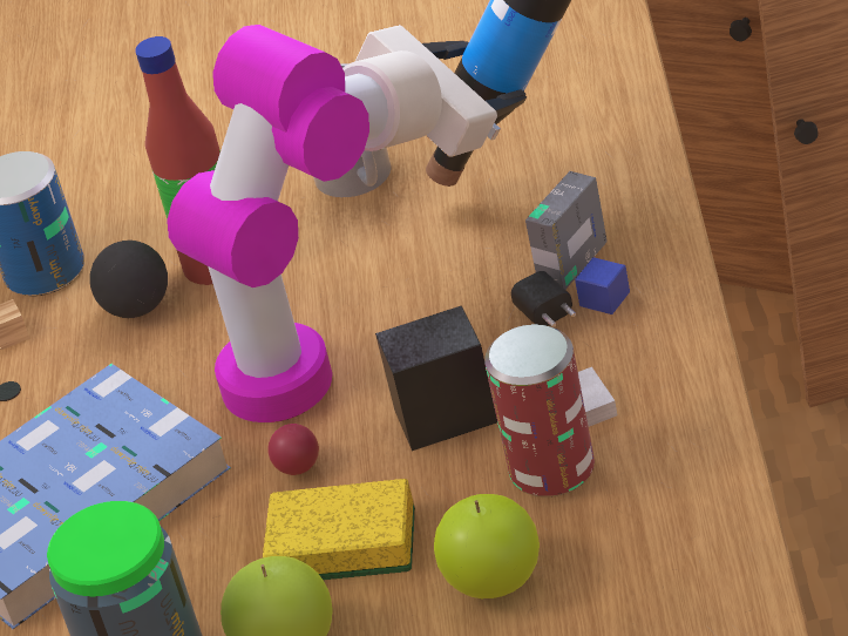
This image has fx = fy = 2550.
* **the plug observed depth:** 207 cm
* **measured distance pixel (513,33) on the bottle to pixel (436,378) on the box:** 31 cm
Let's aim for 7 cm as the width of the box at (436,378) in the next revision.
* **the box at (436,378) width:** 8 cm
